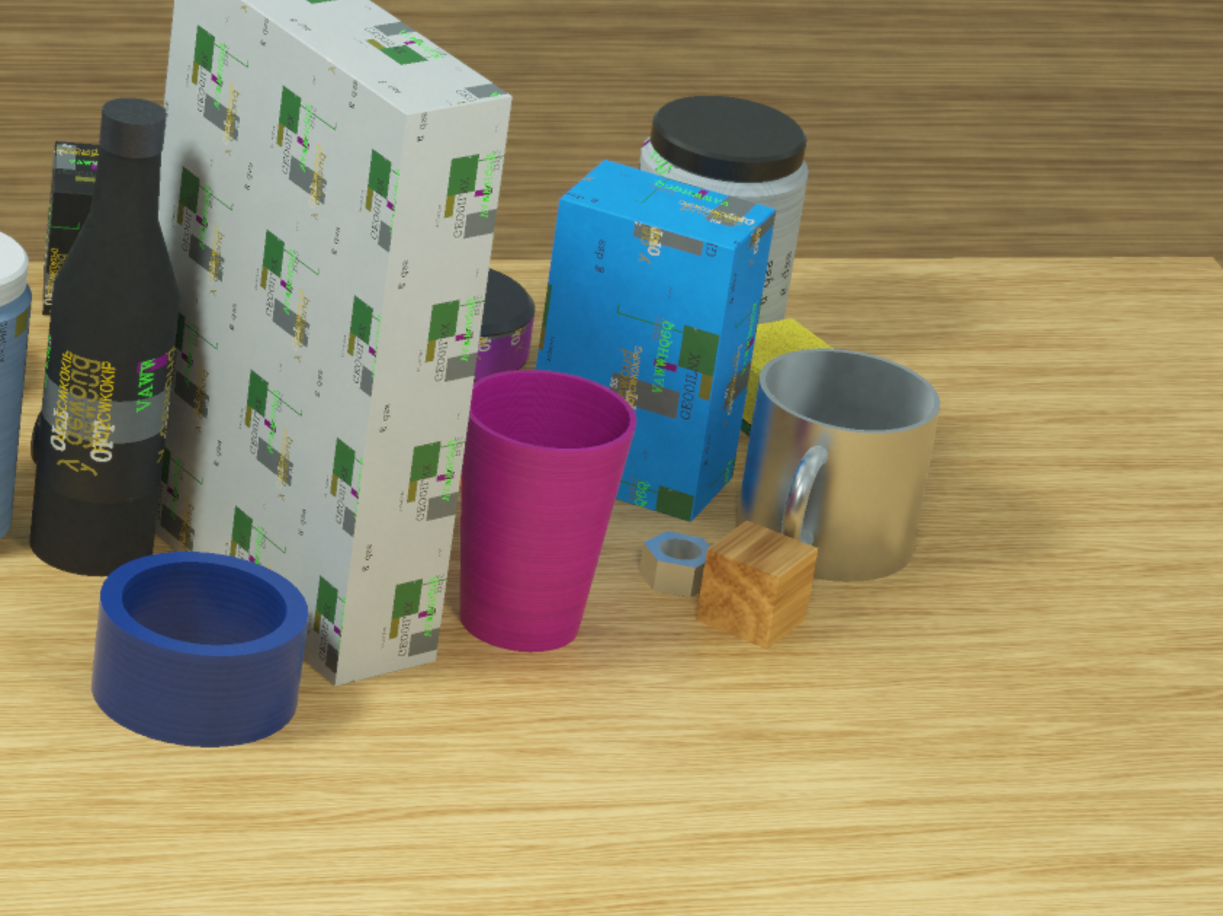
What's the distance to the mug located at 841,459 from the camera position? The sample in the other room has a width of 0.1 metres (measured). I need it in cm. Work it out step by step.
Real size ≈ 8.9 cm
Edge pixels: (748, 450), (926, 480)
Apparent size = sqrt((926 - 748)^2 + (480 - 450)^2) = 181 px
Focal length ≈ 5020 px
Depth = focal length * real size / apparent size = 5020 * 8.9 / 181 = 246.8 cm
